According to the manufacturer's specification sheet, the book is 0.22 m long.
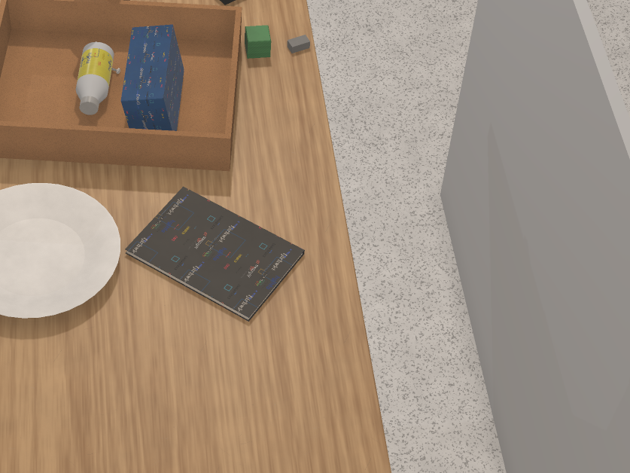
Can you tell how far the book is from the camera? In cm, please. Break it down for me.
Actual size = 22.0 cm (from the question)
Edge pixels: (153, 217), (277, 286)
Apparent size = √((277 − 153)² + (286 − 217)²) = 142 px
Focal length ≈ 1450 px
Distance = focal length × actual size / apparent size = 1450 × 22.0 / 142 = 224.6 cm
